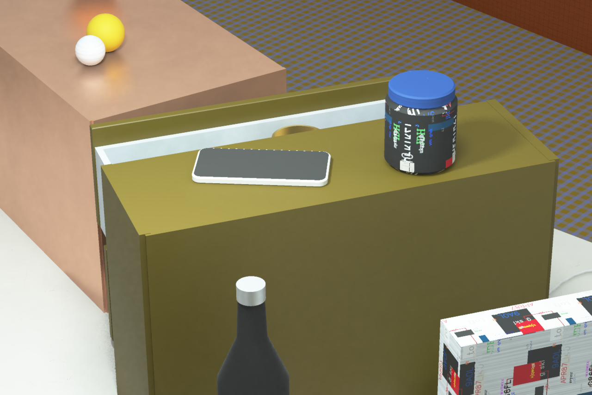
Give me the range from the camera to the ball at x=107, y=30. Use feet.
7 feet
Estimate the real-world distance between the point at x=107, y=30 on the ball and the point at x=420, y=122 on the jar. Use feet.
2 feet
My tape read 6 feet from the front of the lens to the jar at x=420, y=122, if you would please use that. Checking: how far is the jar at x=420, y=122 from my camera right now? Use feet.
6 feet
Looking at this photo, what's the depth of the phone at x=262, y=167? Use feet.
6 feet
